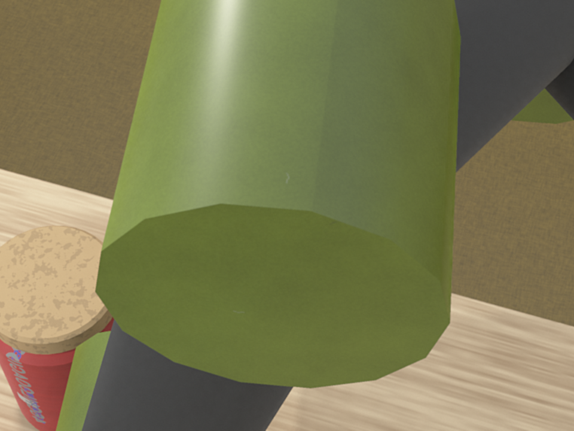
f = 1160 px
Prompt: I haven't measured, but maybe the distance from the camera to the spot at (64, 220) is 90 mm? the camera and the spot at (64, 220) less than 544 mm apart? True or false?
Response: false

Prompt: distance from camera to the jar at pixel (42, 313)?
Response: 590 mm

